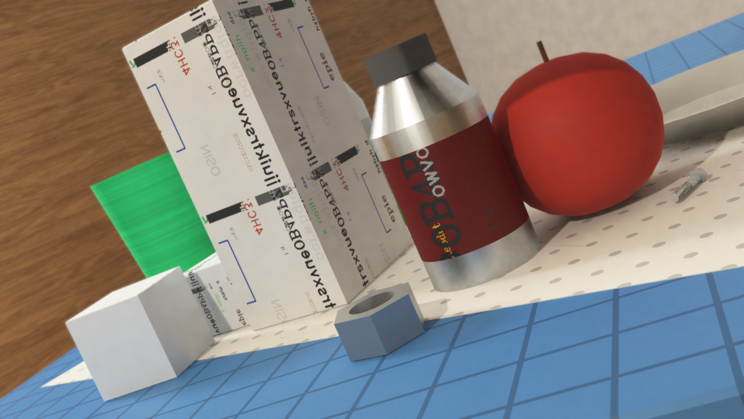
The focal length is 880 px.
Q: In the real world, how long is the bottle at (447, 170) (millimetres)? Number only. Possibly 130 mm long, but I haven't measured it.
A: 108
